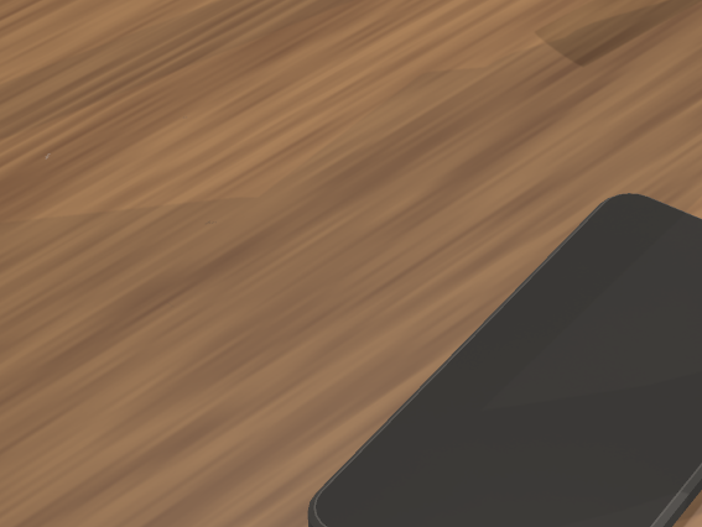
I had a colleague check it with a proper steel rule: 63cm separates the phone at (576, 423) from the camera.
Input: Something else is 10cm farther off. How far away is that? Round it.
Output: 73cm
